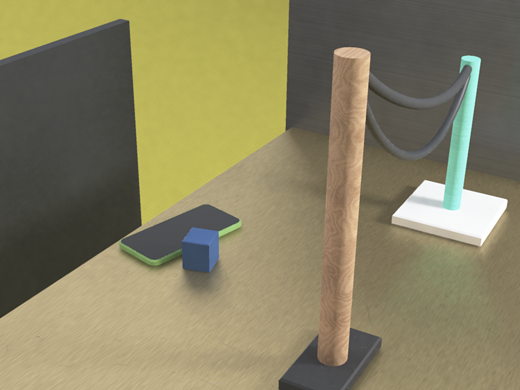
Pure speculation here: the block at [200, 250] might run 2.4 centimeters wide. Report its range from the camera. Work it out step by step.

Real size ~ 4.5 cm
Endpoints: (182, 247), (218, 252)
Apparent size = sqrt((218 - 182)**2 + (252 - 247)**2) = 36 px
Focal length ~ 860 px
Depth = focal length * real size / apparent size = 860 * 4.5 / 36 = 107.5 cm
